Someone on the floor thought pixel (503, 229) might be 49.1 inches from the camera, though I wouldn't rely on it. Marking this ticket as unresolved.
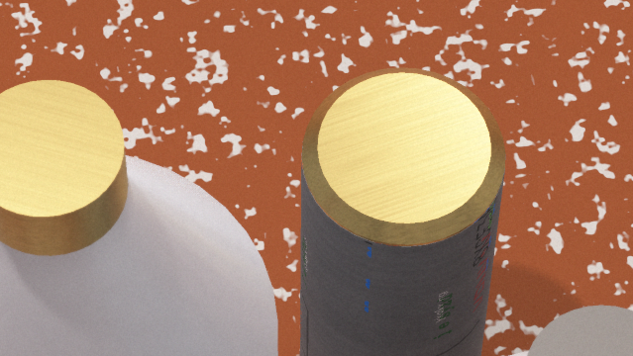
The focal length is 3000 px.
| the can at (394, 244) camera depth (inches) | 30.2 |
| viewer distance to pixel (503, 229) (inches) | 36 |
